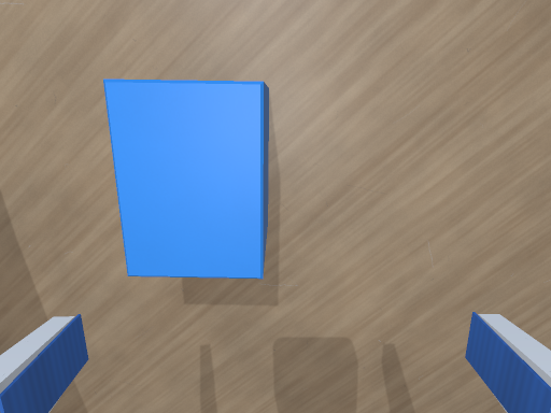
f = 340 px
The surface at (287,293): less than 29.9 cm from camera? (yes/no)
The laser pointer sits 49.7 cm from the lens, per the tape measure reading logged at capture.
yes
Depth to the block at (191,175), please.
Roughly 14.1 cm.
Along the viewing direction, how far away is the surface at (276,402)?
About 27.2 cm.
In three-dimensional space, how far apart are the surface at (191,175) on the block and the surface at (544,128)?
Somewhere around 21.2 cm.
